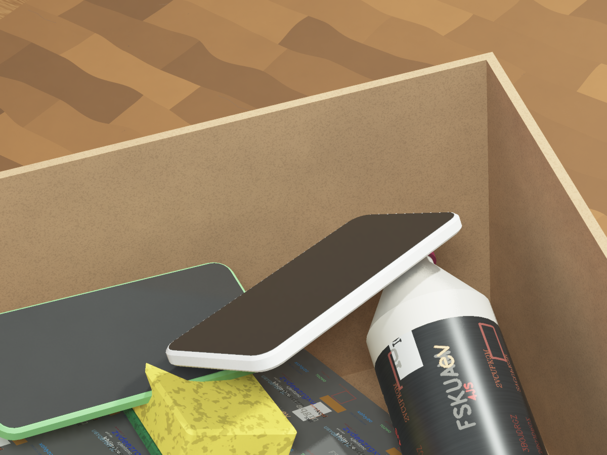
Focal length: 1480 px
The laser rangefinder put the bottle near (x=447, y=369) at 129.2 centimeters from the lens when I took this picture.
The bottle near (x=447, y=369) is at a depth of 129.2 centimeters.
